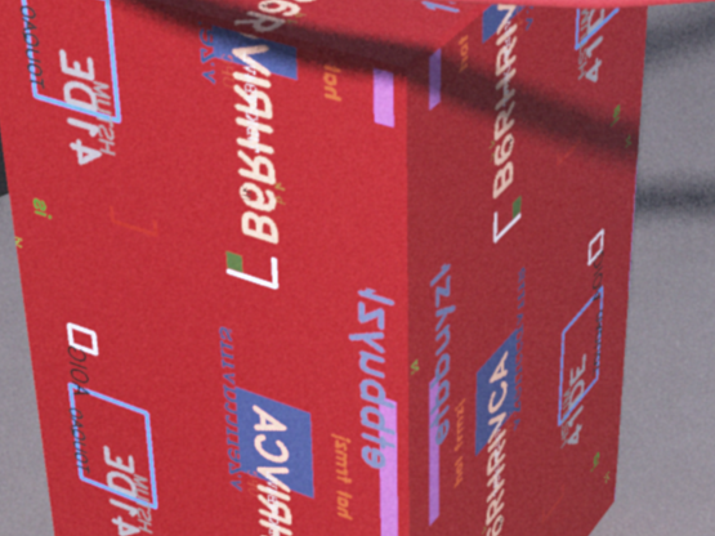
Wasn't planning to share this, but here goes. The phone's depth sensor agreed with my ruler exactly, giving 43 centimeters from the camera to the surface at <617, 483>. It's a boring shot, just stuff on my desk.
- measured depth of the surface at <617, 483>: 43 centimeters
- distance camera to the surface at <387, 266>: 30.5 centimeters
